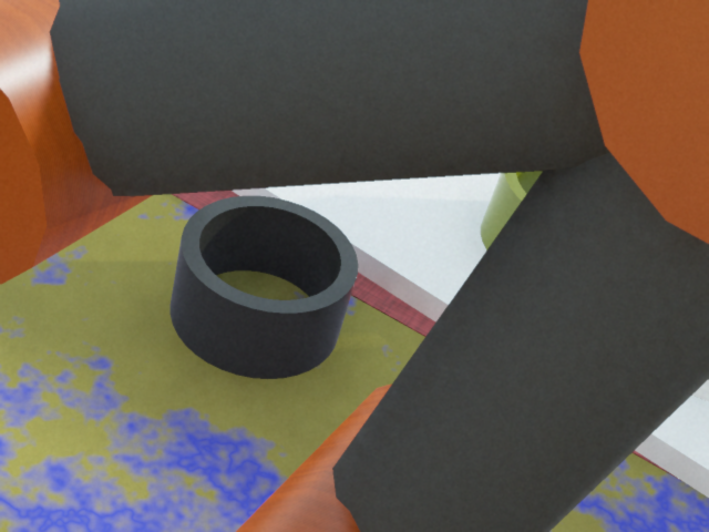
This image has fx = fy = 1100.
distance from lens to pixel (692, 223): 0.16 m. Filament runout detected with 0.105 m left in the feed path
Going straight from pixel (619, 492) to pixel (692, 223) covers 0.298 m.
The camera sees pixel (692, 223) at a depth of 0.16 m.
